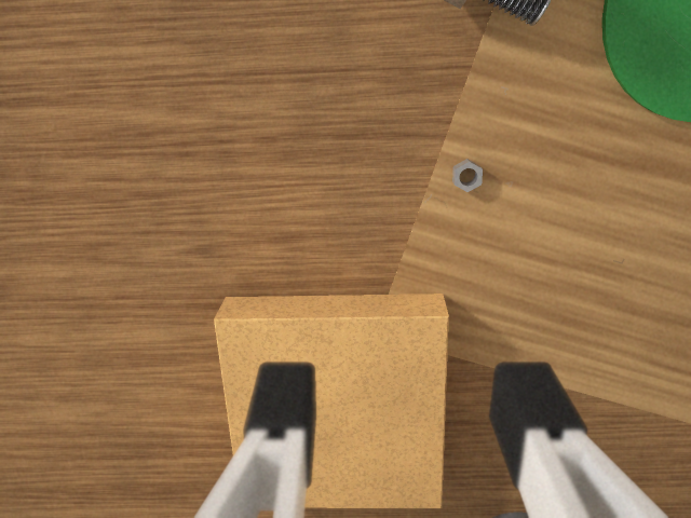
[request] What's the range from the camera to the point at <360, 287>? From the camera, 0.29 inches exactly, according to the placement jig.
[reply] About 12 inches, going by the photo. Is 0.29 inches a typo?
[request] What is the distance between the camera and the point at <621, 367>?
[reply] Estimated at 12 inches.
